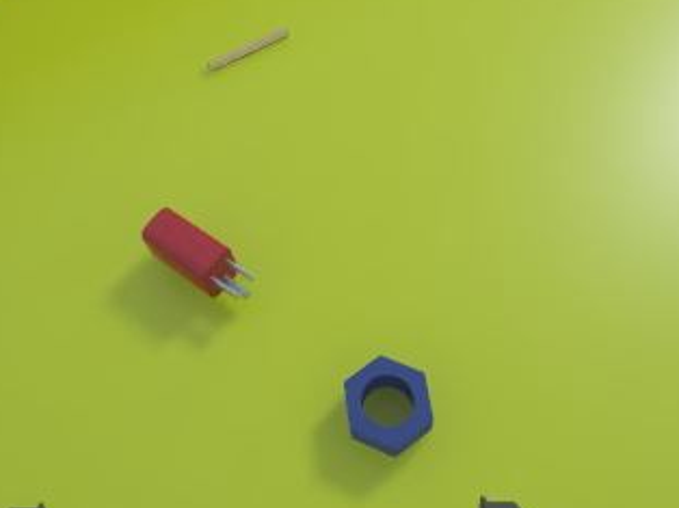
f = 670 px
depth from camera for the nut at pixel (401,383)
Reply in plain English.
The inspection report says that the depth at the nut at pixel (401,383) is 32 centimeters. Seen from the camera, the nut at pixel (401,383) lies at a depth of 32 centimeters.
